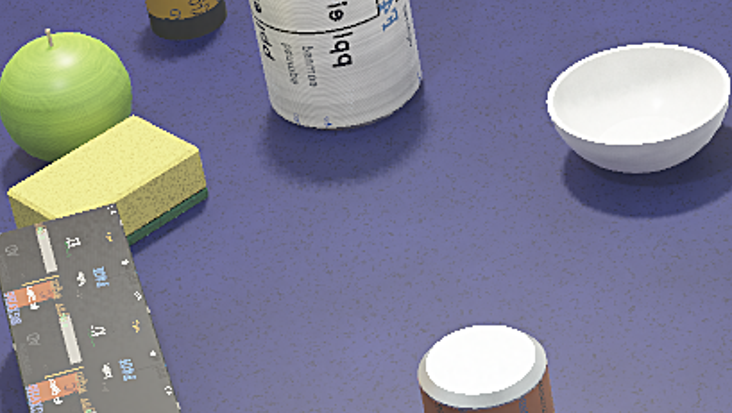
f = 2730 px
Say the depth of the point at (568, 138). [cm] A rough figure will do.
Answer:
143 cm
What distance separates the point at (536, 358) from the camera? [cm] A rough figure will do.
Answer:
111 cm
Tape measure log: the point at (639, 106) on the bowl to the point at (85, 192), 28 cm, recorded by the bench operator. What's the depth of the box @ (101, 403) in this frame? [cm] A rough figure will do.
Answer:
115 cm
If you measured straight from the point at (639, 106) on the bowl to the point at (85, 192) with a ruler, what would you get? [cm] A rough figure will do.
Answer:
28 cm
